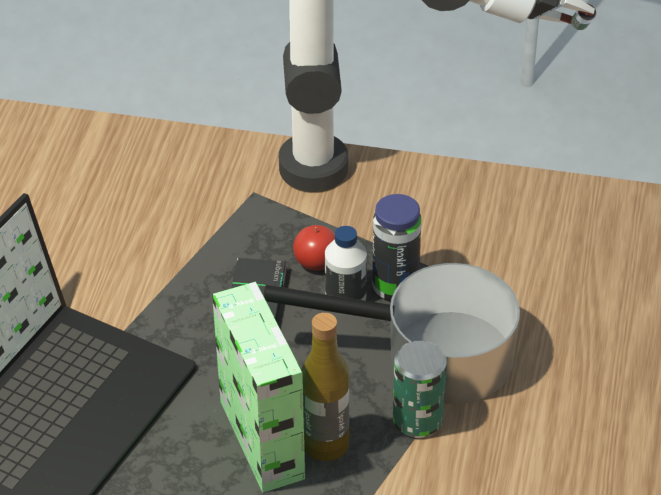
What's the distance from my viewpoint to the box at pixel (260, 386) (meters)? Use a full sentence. Measured from the camera, the box at pixel (260, 386) is 2.12 meters away.
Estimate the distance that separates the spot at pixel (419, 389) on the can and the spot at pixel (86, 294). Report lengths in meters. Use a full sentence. The Euclidean distance from the spot at pixel (419, 389) on the can to the spot at pixel (86, 294) measures 0.53 meters.
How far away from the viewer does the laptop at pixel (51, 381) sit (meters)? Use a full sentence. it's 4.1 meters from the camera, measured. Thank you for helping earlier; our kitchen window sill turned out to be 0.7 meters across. The depth at the laptop at pixel (51, 381) is 4.1 meters.
